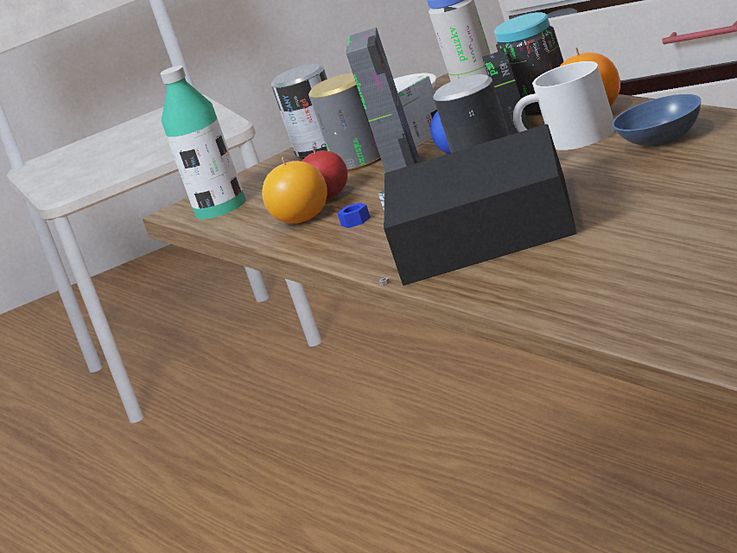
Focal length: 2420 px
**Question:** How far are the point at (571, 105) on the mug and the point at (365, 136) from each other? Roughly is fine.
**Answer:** approximately 0.3 m

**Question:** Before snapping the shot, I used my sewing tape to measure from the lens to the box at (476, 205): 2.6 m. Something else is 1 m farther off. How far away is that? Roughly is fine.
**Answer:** 3.6 m

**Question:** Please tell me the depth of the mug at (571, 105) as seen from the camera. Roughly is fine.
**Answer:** approximately 2.9 m

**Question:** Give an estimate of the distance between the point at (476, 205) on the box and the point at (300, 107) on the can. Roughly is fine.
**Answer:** approximately 0.6 m

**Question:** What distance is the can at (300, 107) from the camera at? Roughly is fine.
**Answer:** approximately 3.2 m

